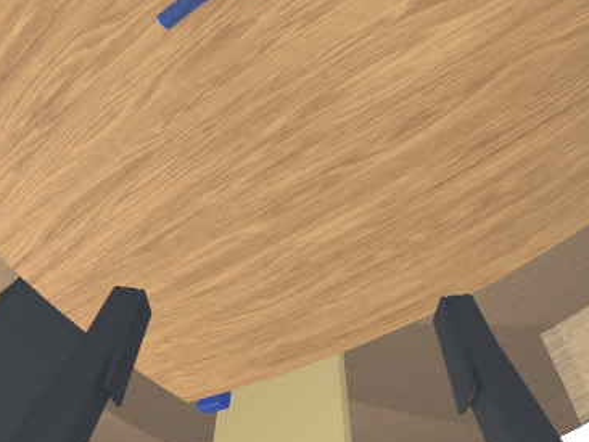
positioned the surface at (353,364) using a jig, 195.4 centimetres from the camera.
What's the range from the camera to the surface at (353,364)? It's 195.4 centimetres.
